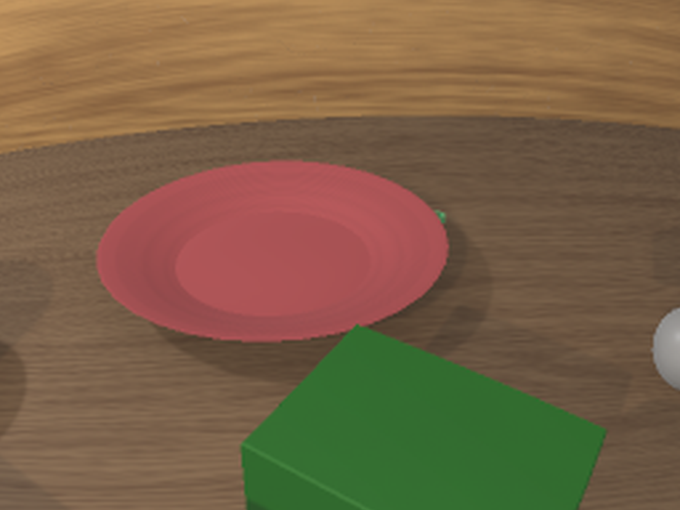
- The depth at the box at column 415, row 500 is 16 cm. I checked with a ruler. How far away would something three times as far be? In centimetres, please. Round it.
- That would be 48 cm.
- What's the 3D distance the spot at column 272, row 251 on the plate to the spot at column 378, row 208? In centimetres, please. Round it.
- 8 cm
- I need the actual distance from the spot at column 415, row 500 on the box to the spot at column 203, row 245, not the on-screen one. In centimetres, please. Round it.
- Straight line: 27 cm.
